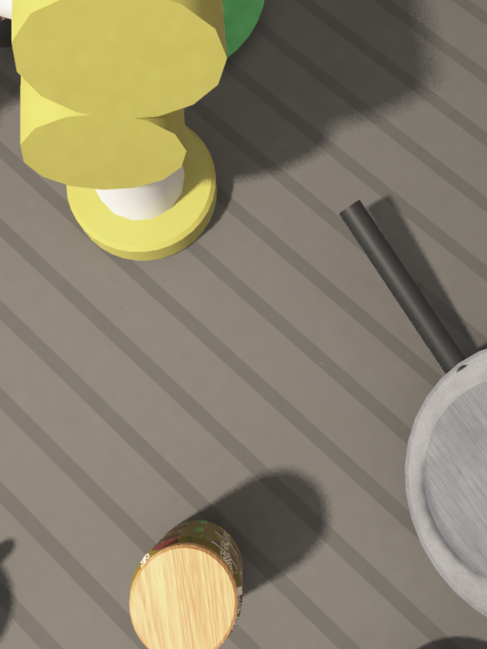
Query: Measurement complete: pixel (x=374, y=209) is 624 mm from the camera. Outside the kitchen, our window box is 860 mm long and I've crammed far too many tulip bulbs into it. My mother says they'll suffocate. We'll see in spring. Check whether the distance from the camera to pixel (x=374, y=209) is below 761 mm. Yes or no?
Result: Yes
